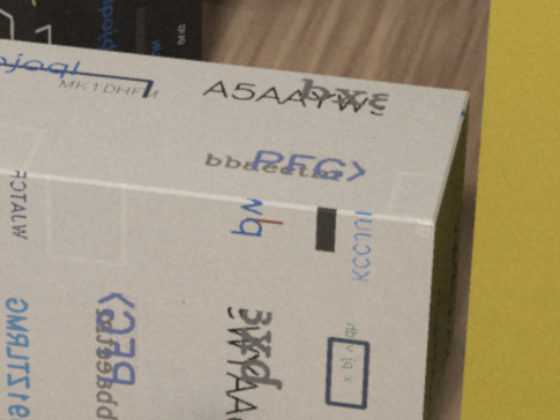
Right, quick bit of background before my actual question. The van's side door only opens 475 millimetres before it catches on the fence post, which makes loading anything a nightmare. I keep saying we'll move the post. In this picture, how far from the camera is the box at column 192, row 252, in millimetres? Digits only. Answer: 761
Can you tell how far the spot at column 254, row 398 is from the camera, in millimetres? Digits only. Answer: 780
